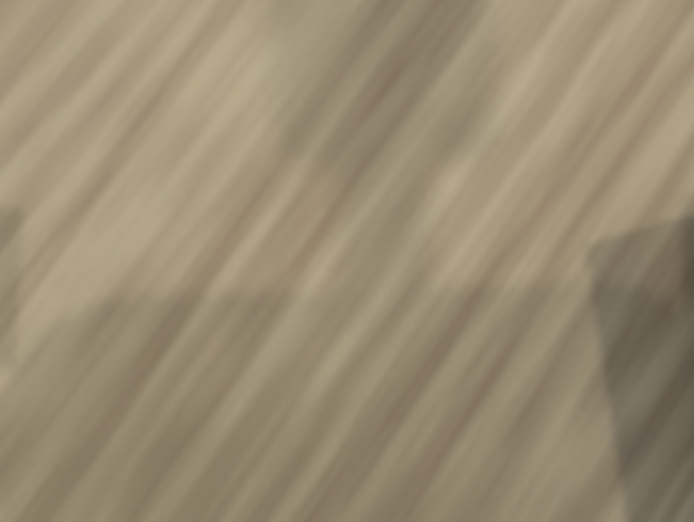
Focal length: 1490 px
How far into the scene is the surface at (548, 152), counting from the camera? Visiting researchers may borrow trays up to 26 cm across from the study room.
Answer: That's 26 cm.
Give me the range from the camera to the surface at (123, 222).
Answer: About 24.4 cm.
